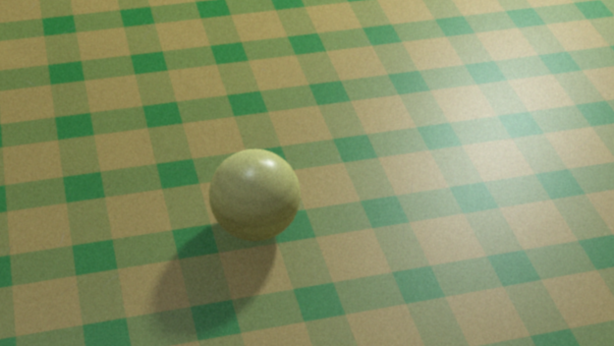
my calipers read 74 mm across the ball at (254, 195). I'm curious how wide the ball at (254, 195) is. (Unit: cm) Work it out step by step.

Actual size ~ 7.4 cm, as given
There's nothing to calculate: the width is 7.4 cm.
